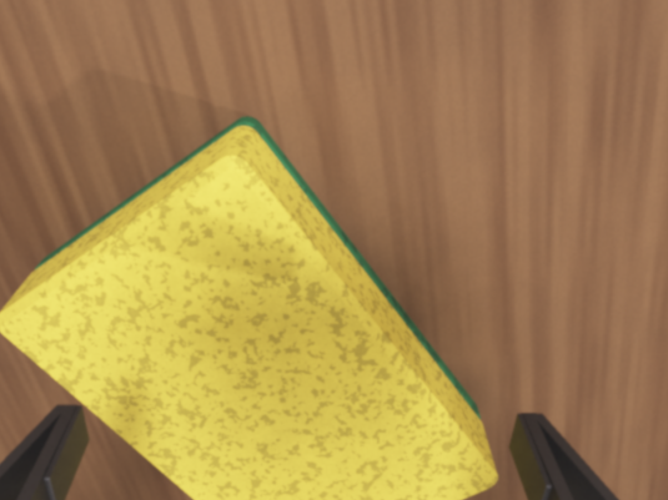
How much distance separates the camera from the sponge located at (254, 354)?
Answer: 138 millimetres
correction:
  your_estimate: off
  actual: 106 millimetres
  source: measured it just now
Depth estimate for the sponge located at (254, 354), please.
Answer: 106 millimetres
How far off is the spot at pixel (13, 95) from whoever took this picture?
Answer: 105 millimetres
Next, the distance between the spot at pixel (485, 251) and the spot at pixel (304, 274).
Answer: 41 millimetres
